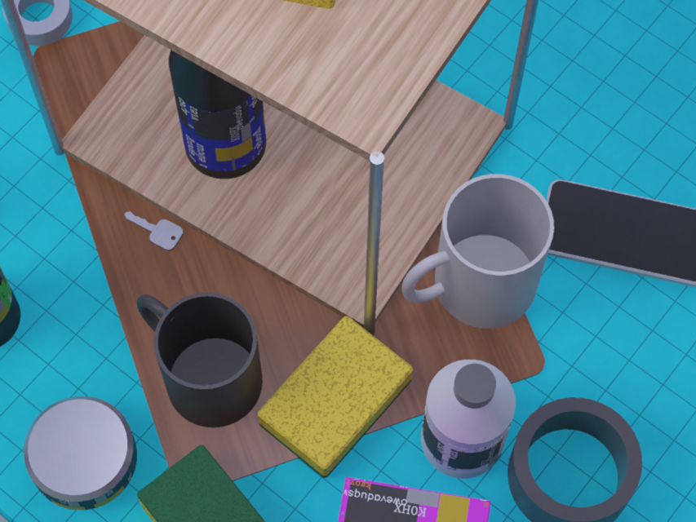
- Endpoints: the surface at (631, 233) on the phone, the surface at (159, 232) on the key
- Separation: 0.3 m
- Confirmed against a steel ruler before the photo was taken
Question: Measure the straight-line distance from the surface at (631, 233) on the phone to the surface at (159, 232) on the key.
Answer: 0.3 m

